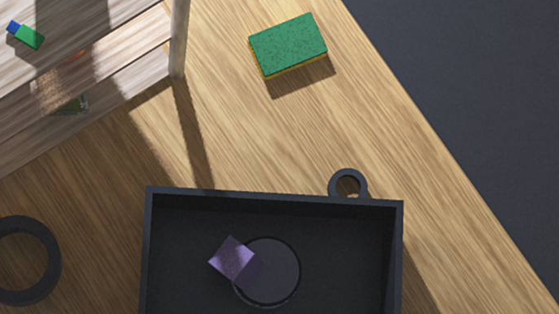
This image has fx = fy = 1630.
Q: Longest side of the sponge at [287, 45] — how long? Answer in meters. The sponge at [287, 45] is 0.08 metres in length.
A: The overall length of the sponge at [287, 45] works out to 0.08 metres.
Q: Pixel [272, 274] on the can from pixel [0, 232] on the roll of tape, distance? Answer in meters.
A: The straight-line distance between pixel [272, 274] on the can and pixel [0, 232] on the roll of tape is 0.29 metres.
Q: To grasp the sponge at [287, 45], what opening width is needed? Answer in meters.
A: Measured across, the sponge at [287, 45] comes to 0.05 metres.
